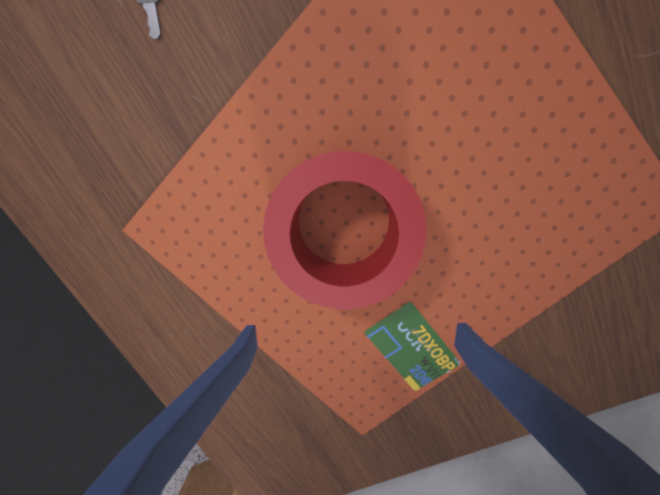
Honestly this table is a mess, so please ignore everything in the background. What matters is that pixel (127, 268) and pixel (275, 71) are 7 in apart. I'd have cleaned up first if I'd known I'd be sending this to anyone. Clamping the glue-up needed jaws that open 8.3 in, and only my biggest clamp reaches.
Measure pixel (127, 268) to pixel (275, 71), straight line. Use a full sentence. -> The distance from pixel (127, 268) to pixel (275, 71) is 7 in.
